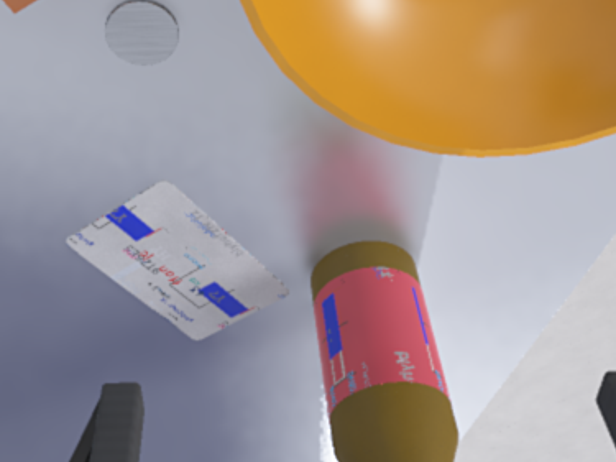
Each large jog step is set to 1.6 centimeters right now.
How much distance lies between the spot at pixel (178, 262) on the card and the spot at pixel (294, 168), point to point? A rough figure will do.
7 centimeters
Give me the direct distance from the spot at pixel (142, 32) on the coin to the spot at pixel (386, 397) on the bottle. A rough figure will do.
15 centimeters
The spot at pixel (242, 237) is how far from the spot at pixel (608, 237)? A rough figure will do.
15 centimeters
